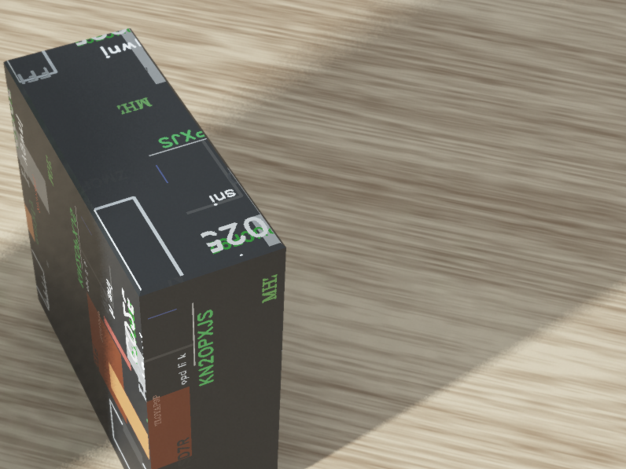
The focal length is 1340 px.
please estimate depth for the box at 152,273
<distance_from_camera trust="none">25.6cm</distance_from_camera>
23.3cm
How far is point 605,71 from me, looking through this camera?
40.4cm
